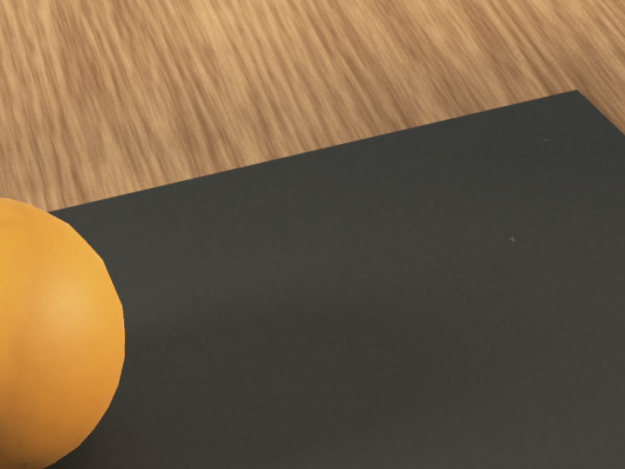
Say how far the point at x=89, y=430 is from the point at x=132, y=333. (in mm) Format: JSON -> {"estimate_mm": 62}
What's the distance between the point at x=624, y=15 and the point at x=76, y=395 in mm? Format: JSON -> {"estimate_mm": 289}
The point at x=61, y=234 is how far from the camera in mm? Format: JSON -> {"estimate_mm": 433}
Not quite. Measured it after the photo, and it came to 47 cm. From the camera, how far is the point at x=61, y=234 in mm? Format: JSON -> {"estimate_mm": 470}
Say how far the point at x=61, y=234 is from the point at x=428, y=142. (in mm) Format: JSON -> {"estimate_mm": 185}
